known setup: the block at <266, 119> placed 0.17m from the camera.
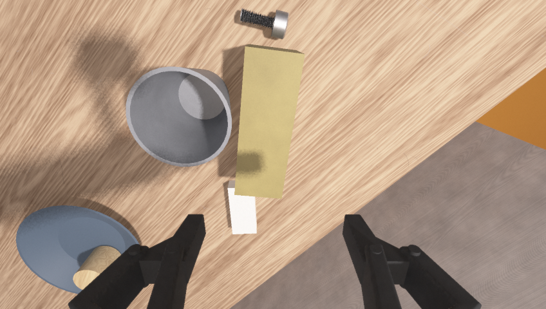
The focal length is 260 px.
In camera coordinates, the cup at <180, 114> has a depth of 0.198m.
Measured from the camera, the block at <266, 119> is 0.17m away.
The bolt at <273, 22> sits 0.174m from the camera.
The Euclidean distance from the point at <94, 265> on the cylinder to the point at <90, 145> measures 0.109m.
